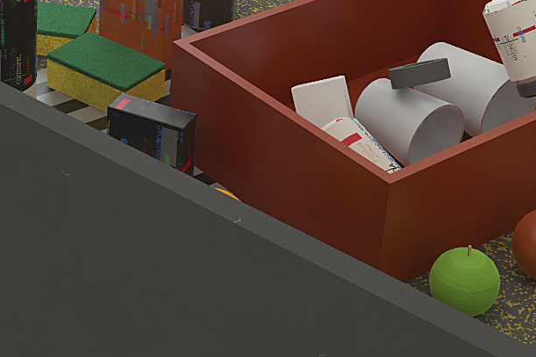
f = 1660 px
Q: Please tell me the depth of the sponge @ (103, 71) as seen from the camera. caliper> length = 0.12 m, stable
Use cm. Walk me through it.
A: Actual size = 12.0 cm (from the question)
Edges: (50, 52), (159, 98)
Apparent size = sqrt((159 - 50)^2 + (98 - 52)^2) = 118 px
Depth = focal length * actual size / apparent size = 1660 * 12.0 / 118 = 168.8 cm
